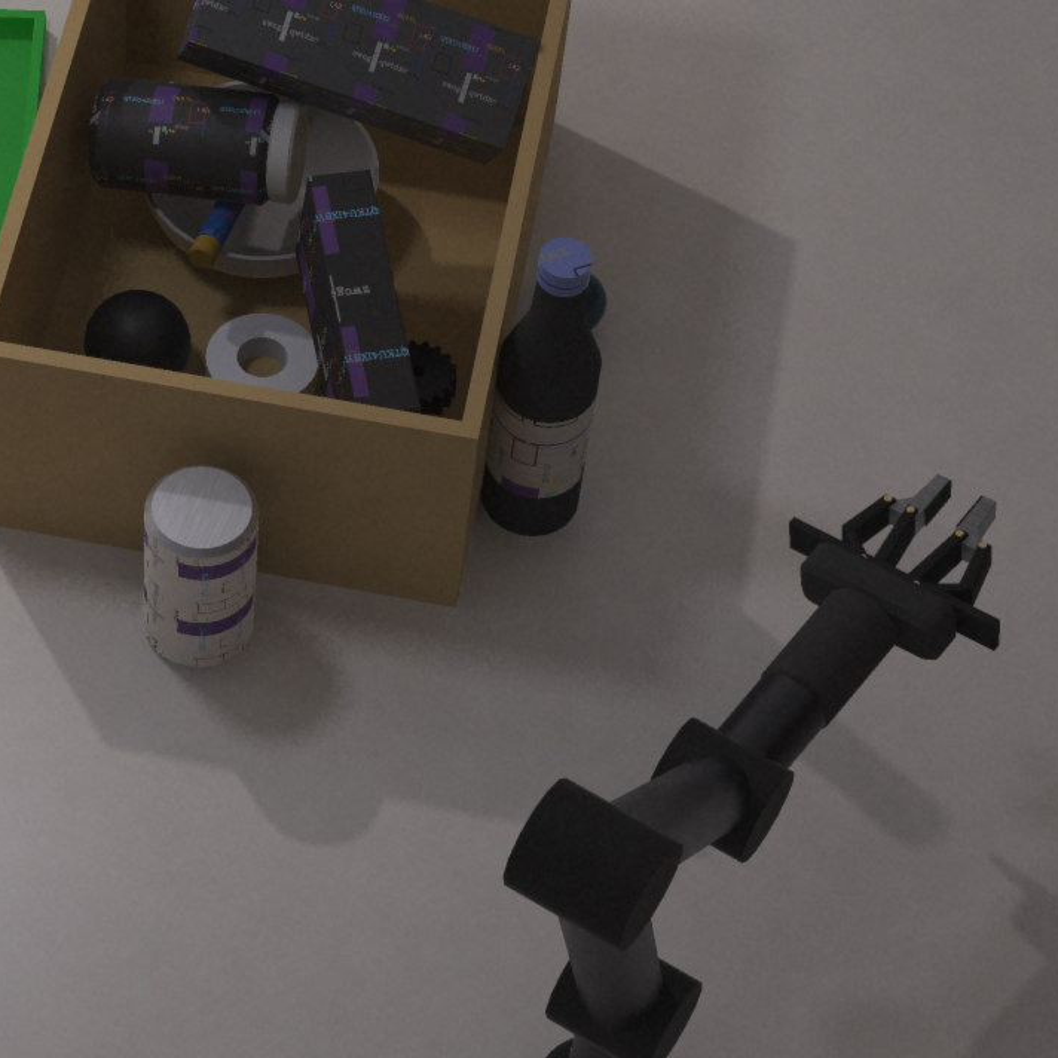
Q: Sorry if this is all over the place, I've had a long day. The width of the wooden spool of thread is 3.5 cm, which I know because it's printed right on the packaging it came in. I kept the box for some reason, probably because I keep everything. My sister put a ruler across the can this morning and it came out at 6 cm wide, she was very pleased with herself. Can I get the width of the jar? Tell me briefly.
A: 6 cm
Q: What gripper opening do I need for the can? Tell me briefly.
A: 6 cm
